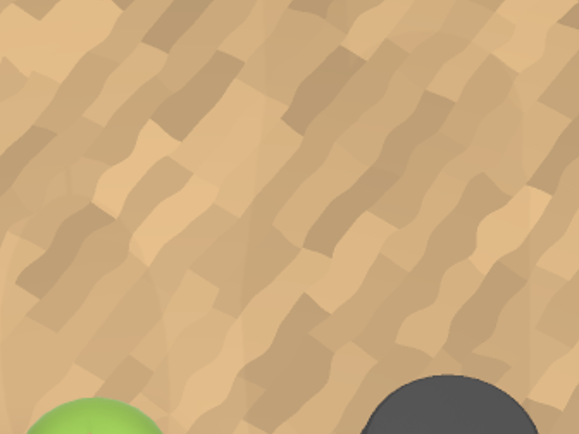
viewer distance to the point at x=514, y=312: 1307 mm
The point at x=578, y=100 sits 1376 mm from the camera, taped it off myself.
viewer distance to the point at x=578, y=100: 1376 mm
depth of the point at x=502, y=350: 1295 mm
